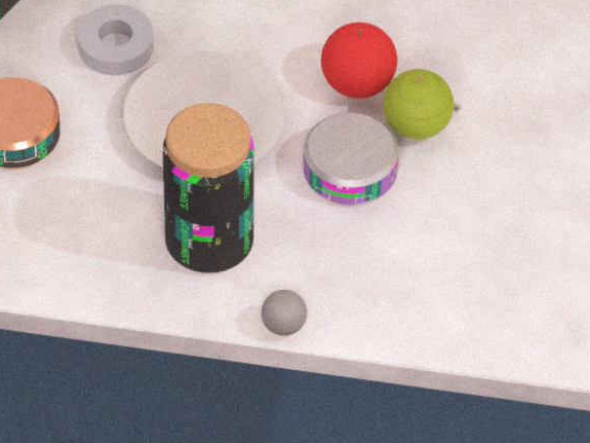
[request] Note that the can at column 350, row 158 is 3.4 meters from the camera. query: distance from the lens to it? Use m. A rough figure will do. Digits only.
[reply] 3.4
